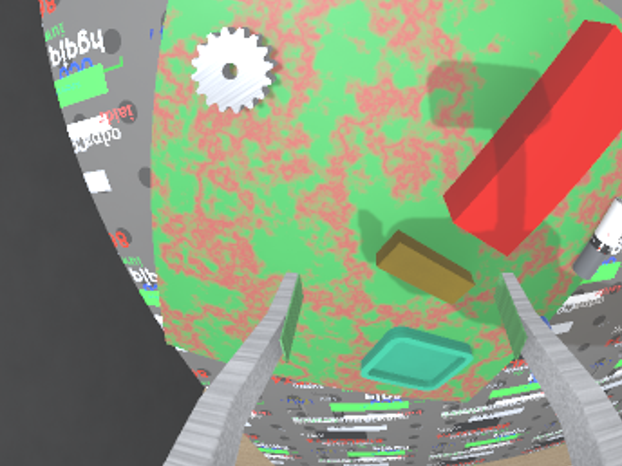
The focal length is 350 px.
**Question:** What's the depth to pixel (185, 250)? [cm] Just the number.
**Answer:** 27

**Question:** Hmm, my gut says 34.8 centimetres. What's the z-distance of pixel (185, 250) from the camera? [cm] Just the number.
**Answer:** 27

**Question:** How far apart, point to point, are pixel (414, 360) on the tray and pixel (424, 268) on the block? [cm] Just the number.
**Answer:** 13.7

